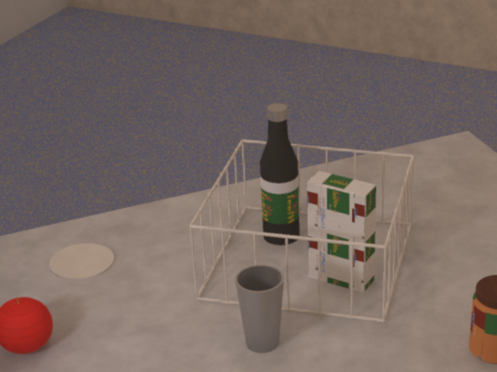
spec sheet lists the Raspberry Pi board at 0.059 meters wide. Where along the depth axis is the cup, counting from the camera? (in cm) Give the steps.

Physical size ≈ 5.6 cm
Edges: (240, 308), (281, 308)
Size in the image = 281 − 240 = 41 px
Focal length ≈ 1070 px
Distance from the camera = focal length × physical size / size in the image = 1070 × 5.6 / 41 = 146.1 cm
